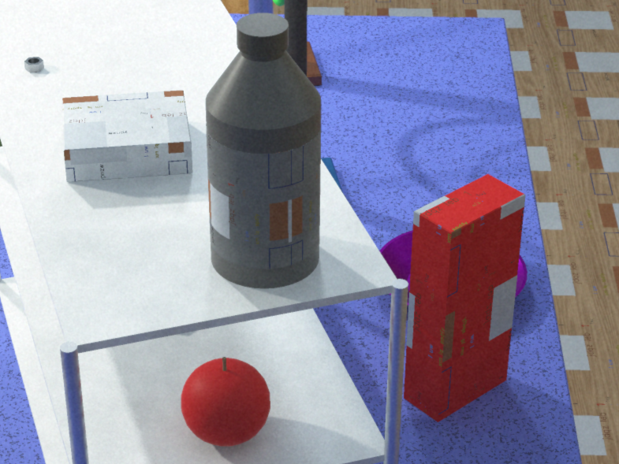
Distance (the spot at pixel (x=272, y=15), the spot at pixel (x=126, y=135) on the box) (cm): 20
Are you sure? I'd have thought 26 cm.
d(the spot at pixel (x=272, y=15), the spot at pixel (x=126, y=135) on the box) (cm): 20
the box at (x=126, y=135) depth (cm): 106
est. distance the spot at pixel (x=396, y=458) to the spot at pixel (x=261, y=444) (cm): 9
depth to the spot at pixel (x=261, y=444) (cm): 105
